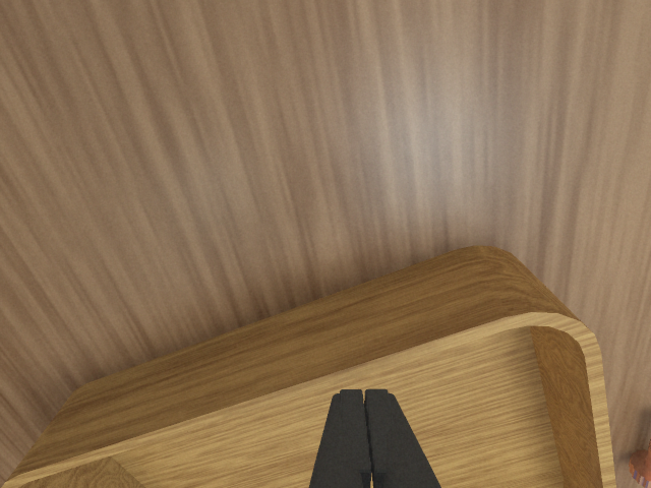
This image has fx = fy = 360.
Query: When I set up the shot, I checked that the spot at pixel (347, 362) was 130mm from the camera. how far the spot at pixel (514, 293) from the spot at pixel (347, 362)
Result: 64mm.
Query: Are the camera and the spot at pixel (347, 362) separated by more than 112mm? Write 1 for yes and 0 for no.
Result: 1
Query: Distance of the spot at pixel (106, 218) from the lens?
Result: 153mm.
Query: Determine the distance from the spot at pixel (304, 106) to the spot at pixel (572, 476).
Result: 250mm.
